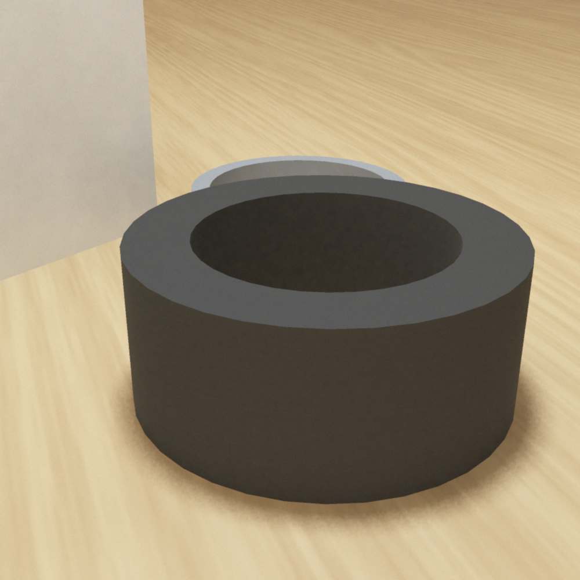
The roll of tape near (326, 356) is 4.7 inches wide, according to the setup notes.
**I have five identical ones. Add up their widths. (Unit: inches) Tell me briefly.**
That would be 23.5 inches.

